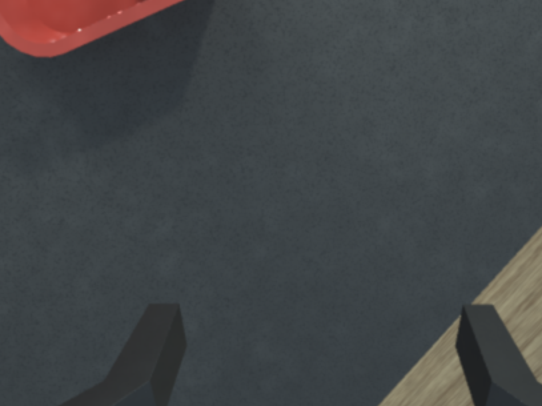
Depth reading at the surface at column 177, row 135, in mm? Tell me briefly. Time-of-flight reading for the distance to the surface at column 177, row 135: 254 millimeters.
Depth: 254 millimeters.
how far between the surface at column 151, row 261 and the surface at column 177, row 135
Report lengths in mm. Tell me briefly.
It comes to 82 millimeters.
